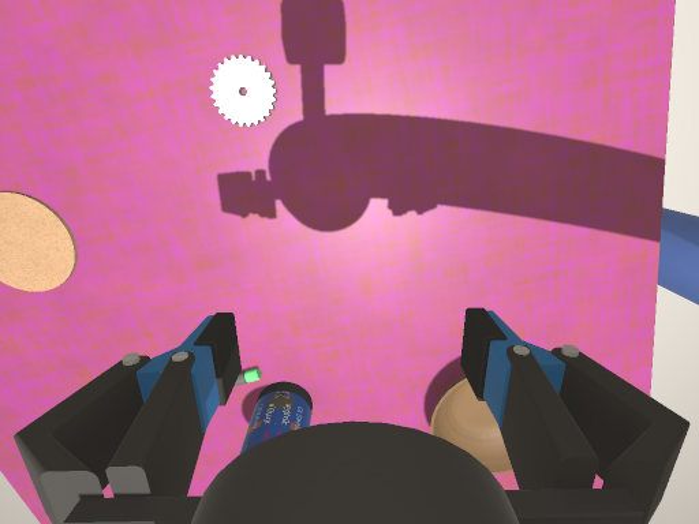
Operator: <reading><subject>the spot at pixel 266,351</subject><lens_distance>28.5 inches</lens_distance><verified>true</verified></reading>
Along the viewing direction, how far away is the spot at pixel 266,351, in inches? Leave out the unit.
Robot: 28.5
